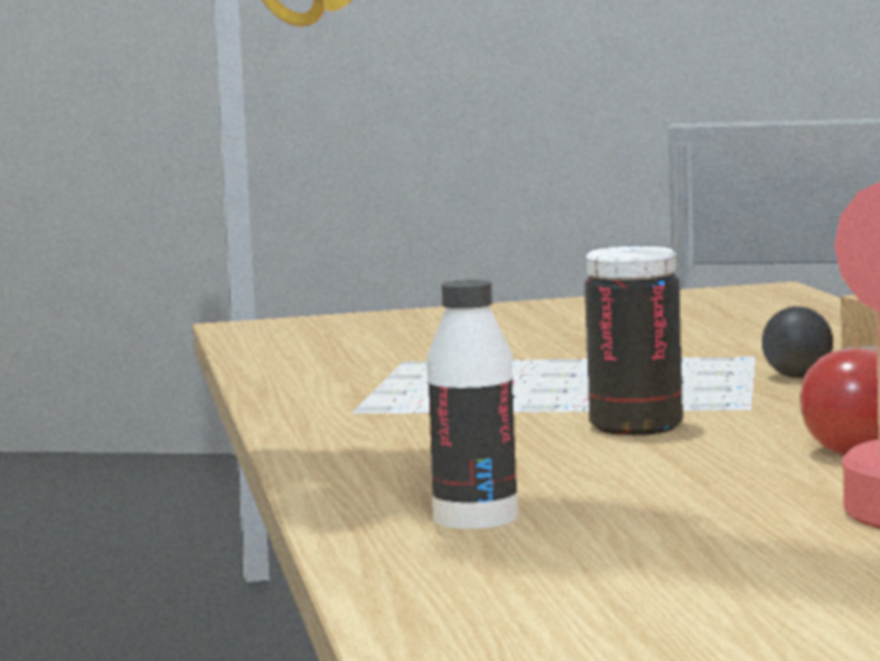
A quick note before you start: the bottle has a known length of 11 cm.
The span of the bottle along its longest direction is 11 cm.
